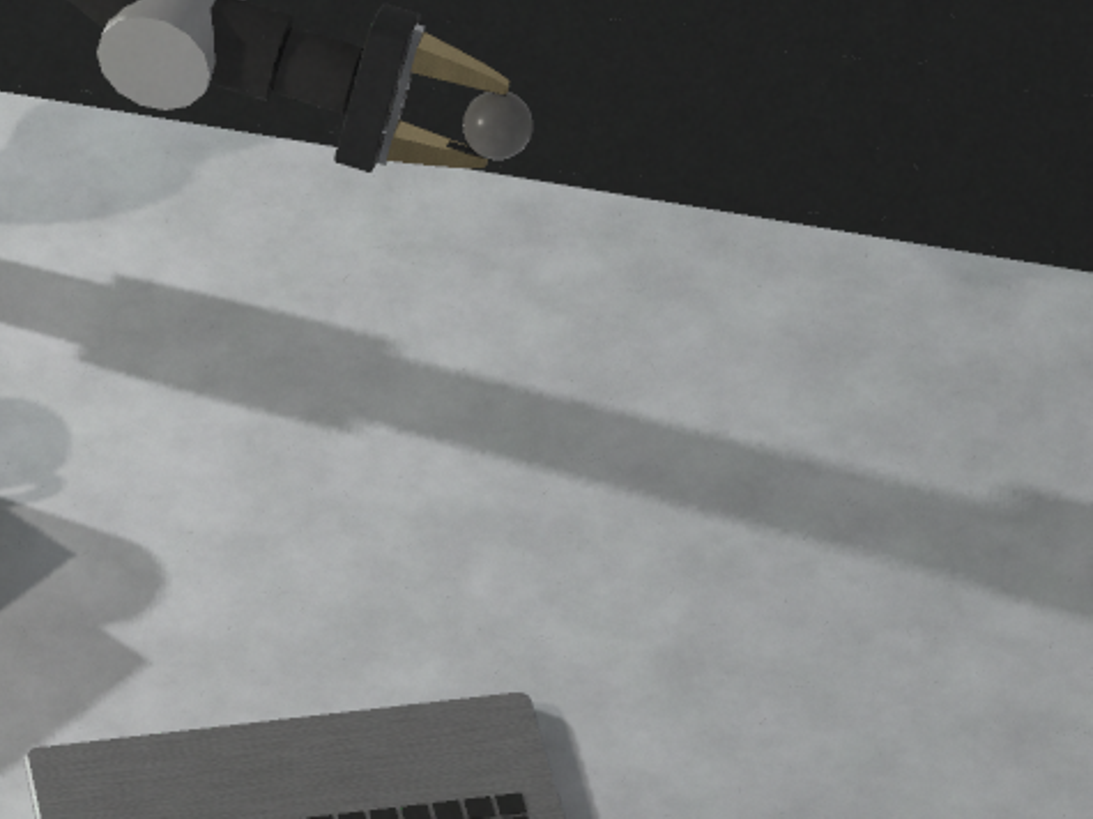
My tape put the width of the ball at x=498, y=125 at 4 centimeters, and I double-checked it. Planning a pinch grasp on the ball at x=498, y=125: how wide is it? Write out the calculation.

Actual span = 4.0 cm (from the question)
So the width is 4.0 cm.
